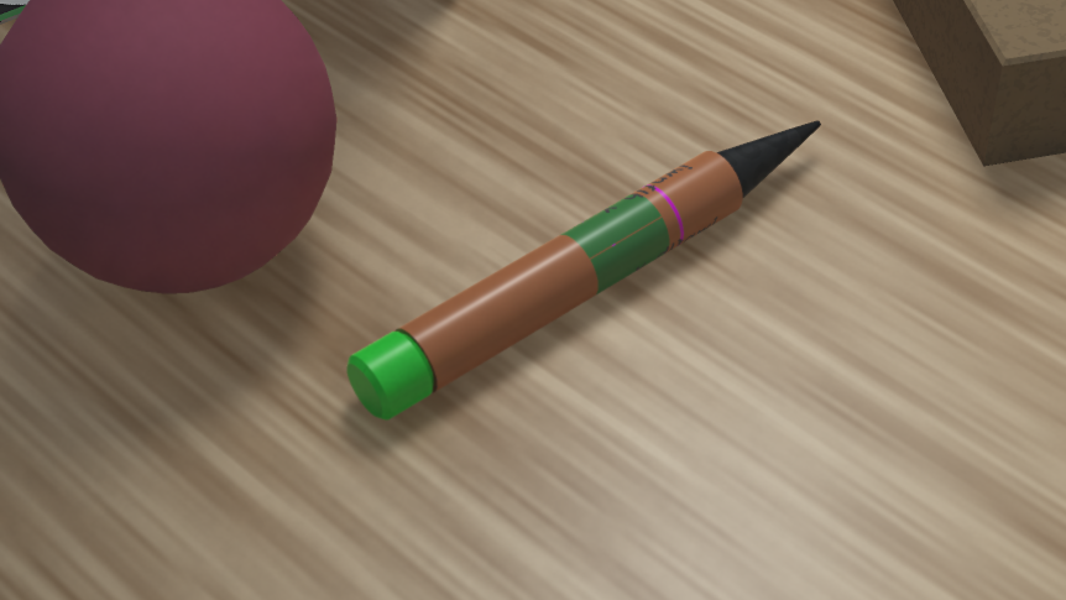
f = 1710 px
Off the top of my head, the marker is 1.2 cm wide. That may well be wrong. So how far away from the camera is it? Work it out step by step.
True span ≈ 1.2 cm
Edge pixels: (570, 229), (605, 287)
Span in pixels = √((605 − 570)² + (287 − 229)²) = 68 px
Distance = focal length × true span ÷ span in pixels = 1710 × 1.2 ÷ 68 = 30.2 cm
